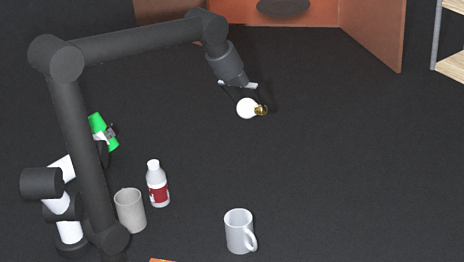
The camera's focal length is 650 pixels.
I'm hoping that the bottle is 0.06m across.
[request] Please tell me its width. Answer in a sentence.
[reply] I'd estimate 0.05m.
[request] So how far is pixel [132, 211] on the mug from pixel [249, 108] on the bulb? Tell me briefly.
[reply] Around 0.39m, point to point.
